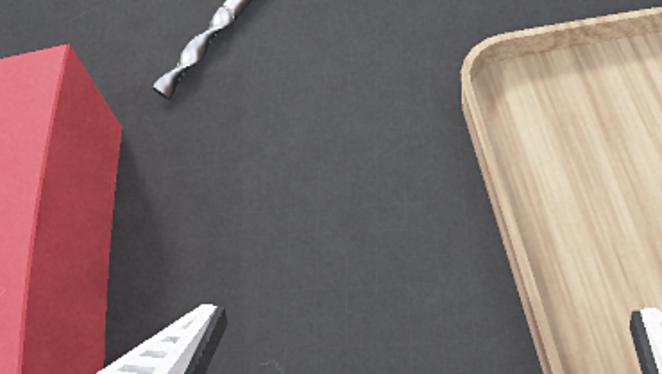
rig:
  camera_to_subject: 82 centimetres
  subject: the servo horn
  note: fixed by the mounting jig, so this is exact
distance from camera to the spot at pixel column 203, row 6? I'd say 28.2 centimetres.
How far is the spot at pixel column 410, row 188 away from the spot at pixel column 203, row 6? The distance is about 12.1 centimetres.
